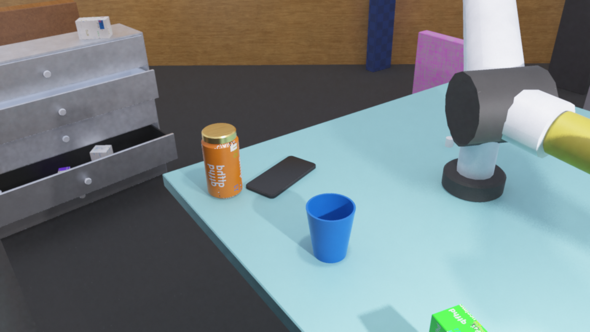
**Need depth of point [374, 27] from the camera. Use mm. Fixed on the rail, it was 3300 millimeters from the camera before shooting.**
3300

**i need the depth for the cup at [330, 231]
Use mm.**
621

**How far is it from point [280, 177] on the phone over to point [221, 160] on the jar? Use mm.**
125

